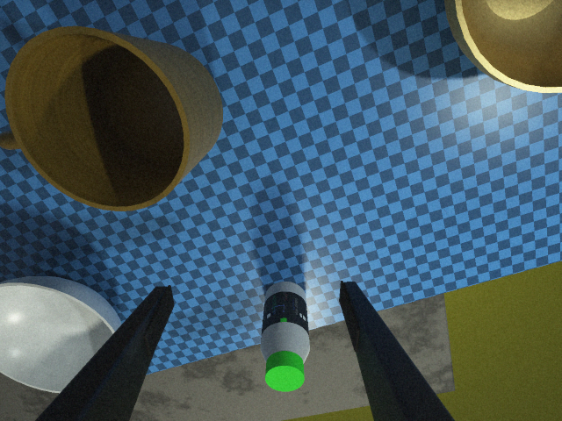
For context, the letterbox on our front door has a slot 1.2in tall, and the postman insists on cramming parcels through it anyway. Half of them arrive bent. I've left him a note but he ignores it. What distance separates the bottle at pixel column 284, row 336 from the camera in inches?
9.6in
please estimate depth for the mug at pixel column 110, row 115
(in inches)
9.2in
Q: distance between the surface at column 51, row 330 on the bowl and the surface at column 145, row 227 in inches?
7.1in
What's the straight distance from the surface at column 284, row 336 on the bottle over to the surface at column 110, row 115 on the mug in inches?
8.7in
